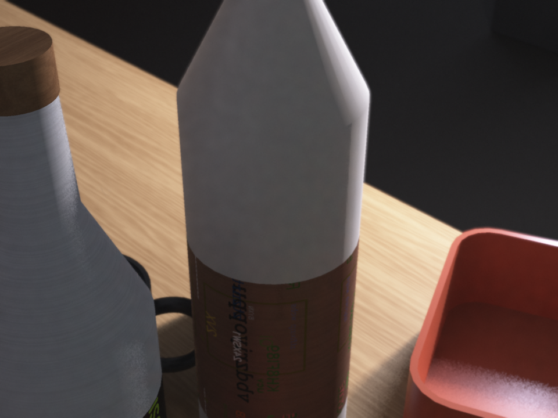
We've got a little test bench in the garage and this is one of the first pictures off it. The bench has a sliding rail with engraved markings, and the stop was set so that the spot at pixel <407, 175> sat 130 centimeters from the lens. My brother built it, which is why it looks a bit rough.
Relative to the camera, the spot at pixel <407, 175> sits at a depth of 130 centimeters.
